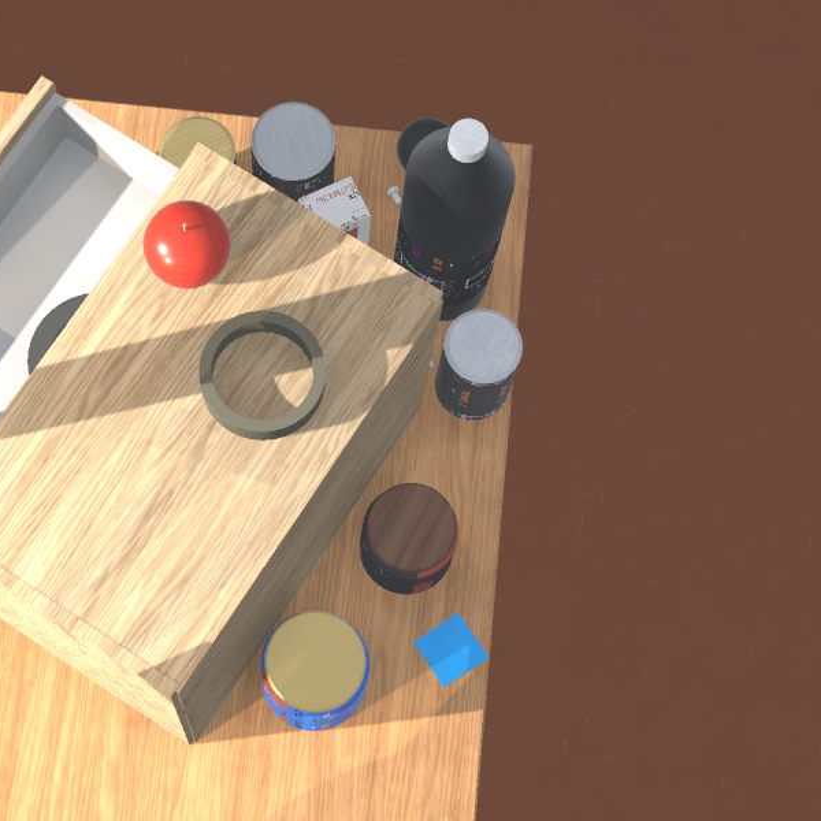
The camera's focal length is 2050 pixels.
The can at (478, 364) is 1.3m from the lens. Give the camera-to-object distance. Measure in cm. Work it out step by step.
Distance from the camera = 130.0 cm (from the question)
No estimate is needed, so the answer is 130.0 cm.
